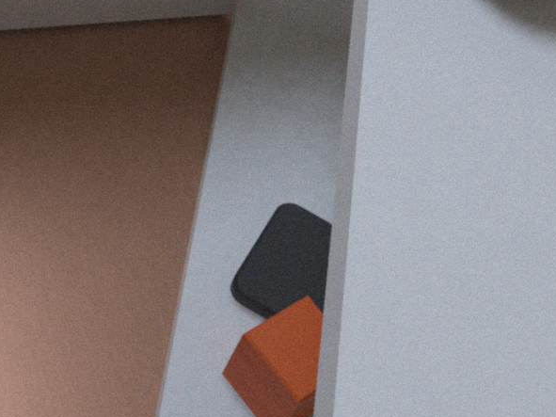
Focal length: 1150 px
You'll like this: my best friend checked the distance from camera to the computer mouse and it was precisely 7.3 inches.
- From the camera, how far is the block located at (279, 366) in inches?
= 19.6
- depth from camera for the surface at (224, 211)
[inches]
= 23.2
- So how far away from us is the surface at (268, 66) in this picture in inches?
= 25.9
